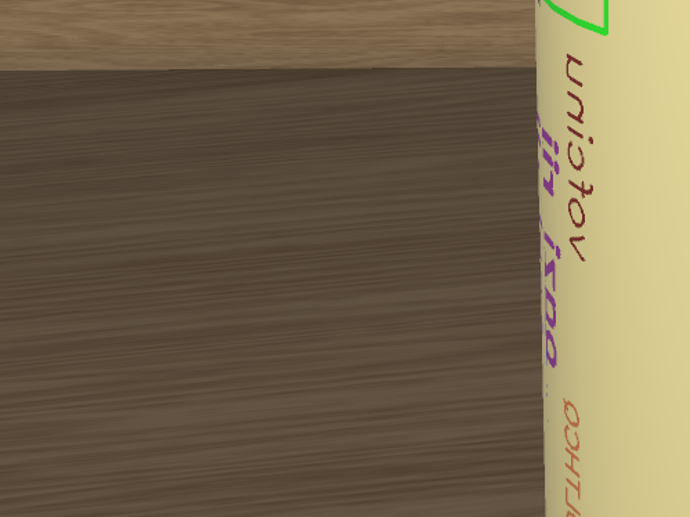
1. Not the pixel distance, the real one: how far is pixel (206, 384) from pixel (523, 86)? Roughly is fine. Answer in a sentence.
I'd say 0.74 m.
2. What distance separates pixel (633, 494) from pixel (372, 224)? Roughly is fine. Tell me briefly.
Around 2.22 m, point to point.
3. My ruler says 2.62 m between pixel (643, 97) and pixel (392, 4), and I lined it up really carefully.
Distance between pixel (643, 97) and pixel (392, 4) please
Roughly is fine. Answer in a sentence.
I get 2.62 m.
